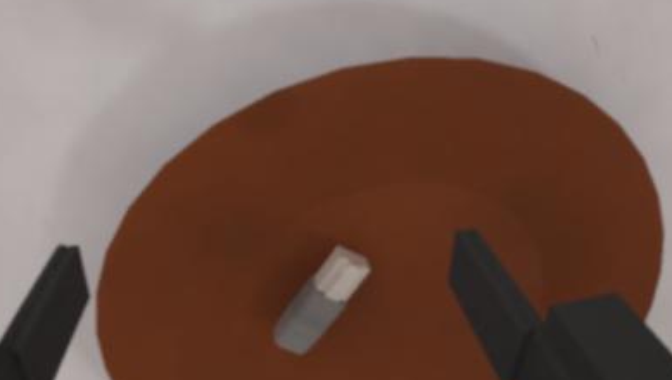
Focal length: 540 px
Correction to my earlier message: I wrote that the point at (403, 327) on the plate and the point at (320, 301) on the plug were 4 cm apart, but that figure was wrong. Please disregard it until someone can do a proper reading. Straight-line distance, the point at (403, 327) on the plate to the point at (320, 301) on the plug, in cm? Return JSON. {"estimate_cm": 4.4}
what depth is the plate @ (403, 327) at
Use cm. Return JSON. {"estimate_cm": 20.2}
